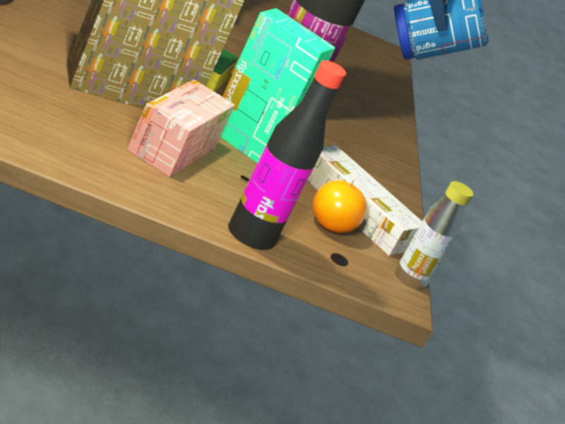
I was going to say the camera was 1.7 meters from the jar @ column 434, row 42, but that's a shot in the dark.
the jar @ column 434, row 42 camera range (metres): 1.97
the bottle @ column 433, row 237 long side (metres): 0.14
